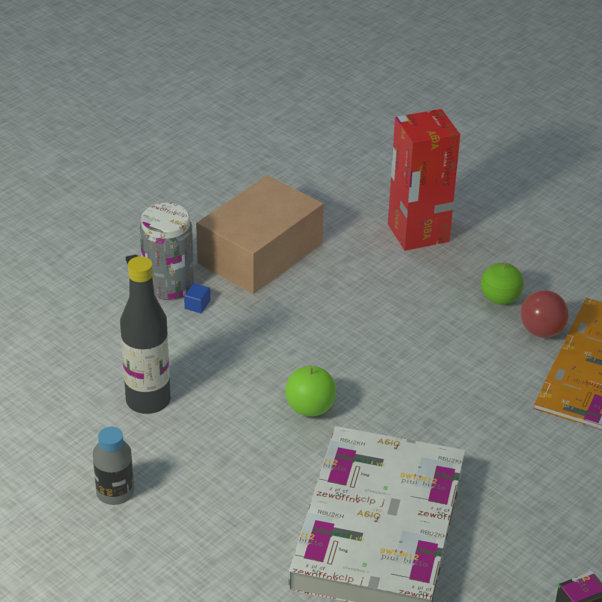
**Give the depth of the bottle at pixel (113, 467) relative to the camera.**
1.93 meters

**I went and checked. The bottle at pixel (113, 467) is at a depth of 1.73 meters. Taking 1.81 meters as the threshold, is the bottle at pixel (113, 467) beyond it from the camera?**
No

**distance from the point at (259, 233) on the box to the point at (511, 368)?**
0.37 meters

